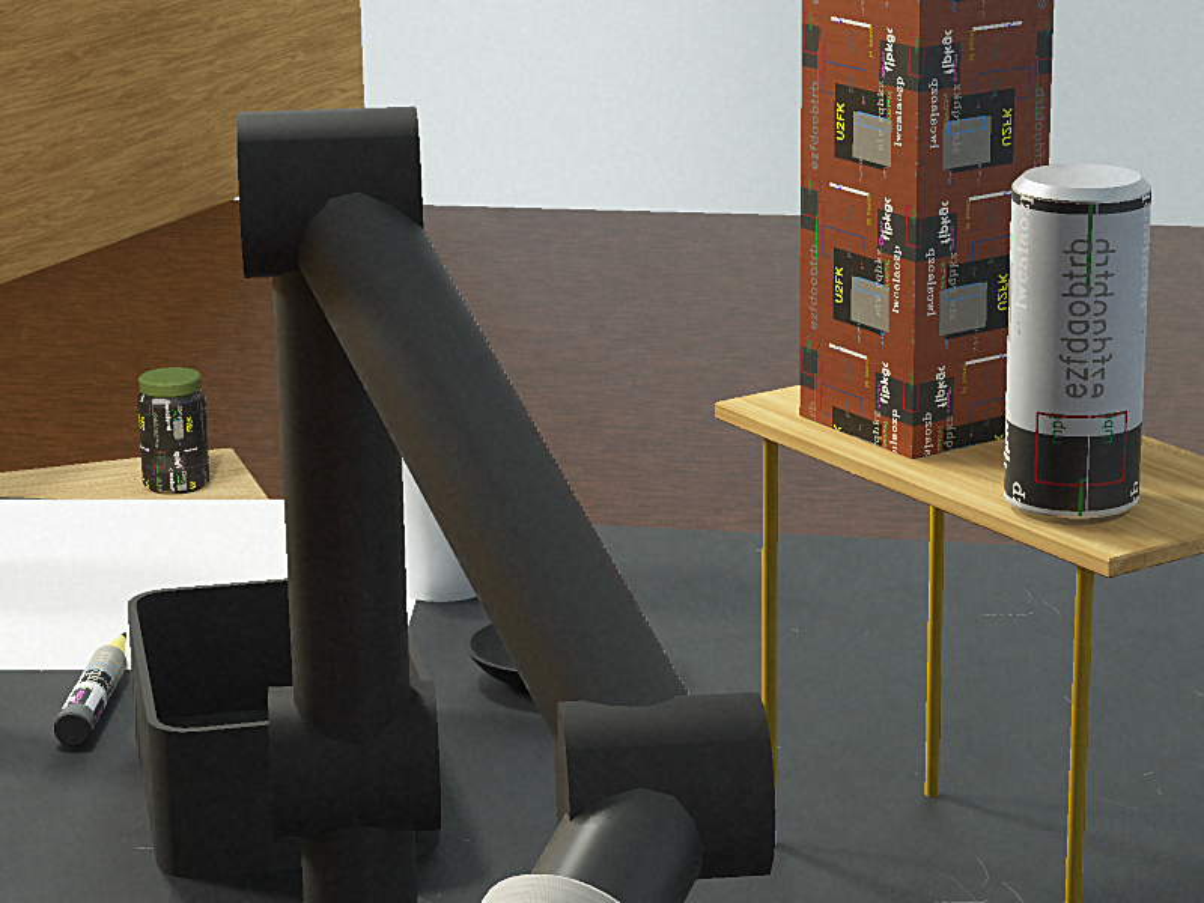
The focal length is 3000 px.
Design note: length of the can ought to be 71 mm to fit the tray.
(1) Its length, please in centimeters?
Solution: around 13.9 centimetres
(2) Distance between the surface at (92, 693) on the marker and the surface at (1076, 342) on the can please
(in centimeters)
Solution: around 60.8 centimetres
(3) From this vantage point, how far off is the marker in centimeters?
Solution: around 153 centimetres
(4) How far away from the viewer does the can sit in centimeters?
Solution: around 114.5 centimetres
